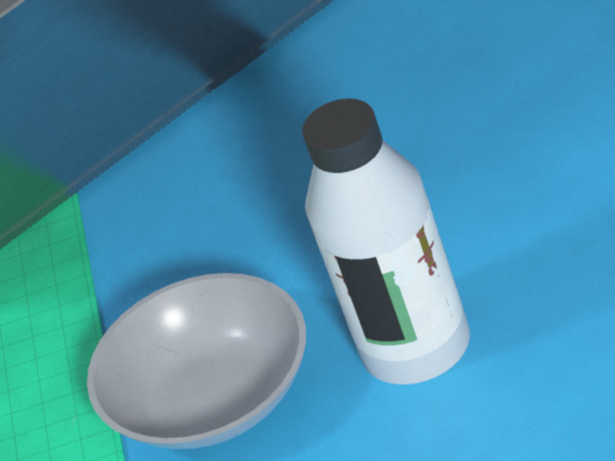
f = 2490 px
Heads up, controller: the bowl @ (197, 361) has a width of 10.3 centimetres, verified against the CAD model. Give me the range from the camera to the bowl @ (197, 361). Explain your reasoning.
Real span ≈ 10.3 cm (given)
Edges: (97, 413), (300, 311)
Apparent span = √((300 − 97)² + (413 − 311)²) = 227 px
Depth = focal length × real span ÷ apparent span = 2490 × 10.3 ÷ 227 = 113.0 cm
